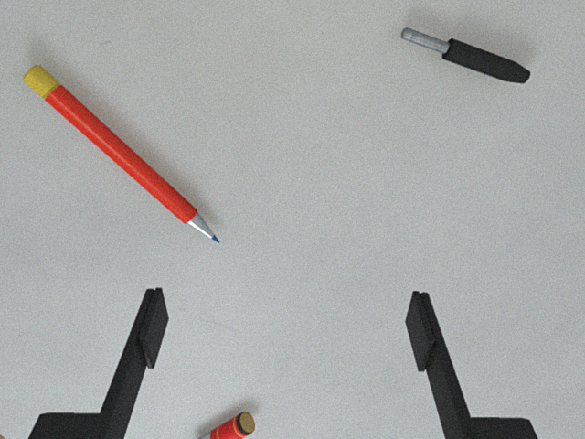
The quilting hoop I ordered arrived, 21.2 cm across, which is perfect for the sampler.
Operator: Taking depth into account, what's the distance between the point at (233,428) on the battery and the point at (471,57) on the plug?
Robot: 25.3 cm
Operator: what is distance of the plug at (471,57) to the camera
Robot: 15.4 cm
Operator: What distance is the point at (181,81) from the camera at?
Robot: 16.7 cm
